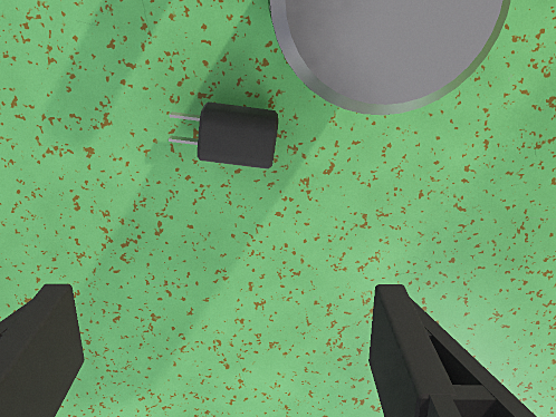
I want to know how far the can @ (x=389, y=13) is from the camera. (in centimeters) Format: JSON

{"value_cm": 13.3}

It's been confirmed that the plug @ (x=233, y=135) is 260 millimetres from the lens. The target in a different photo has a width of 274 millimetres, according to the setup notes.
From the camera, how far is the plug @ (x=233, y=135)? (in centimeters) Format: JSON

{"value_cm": 26}

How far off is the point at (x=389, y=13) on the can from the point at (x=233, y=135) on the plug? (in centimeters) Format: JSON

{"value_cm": 13.1}

